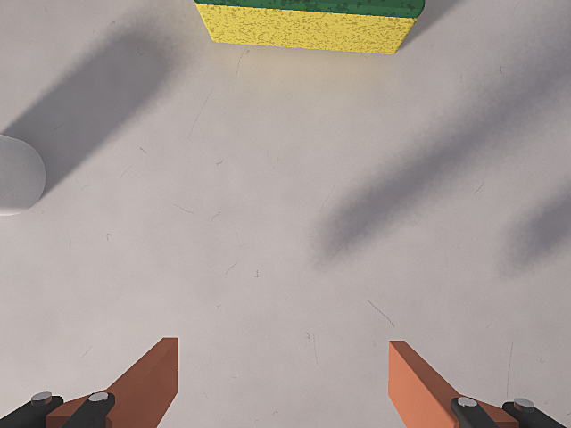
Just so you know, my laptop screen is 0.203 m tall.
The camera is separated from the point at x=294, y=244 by 0.185 m.
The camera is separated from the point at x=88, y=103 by 0.188 m.
